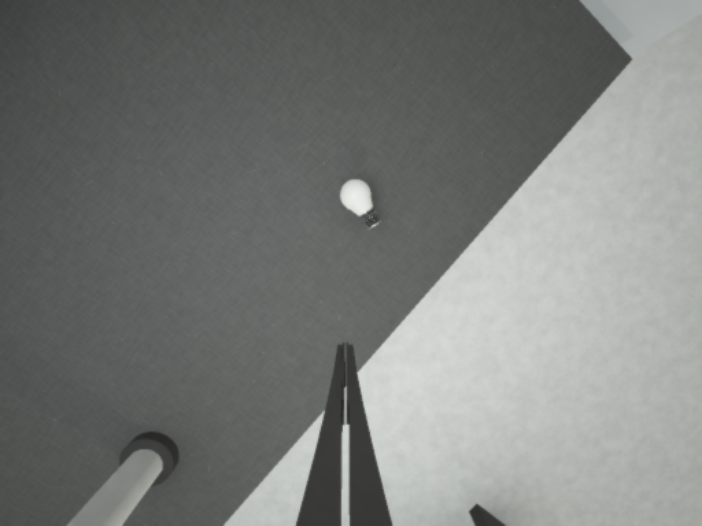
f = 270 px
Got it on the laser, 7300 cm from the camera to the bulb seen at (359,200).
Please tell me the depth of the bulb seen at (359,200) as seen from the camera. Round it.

I think there's been a mix-up: it looks like 40 cm, not 7300 cm.

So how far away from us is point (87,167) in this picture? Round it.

42 cm

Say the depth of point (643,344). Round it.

138 cm

